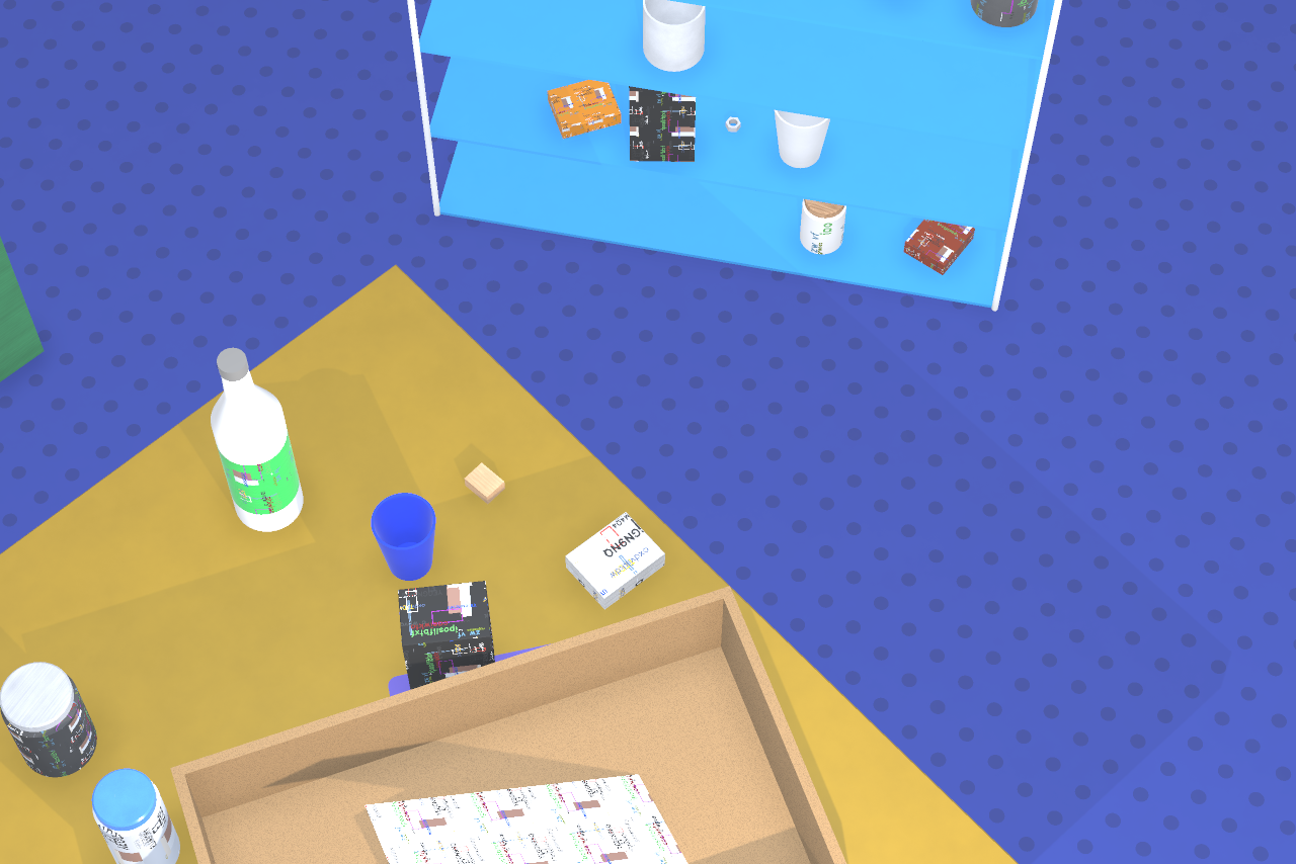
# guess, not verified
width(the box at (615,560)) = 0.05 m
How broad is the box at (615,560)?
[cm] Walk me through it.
Distance from the camera ≈ 286.4 cm
Endpoints: (582, 584), (647, 536)
Span in the image = sqrt((647 - 582)^2 + (584 - 536)^2) = 81 px
Focal length ≈ 2640 px
Actual span = distance from the camera * span in the image / focal length = 286.4 * 81 / 2640 = 8.8 cm
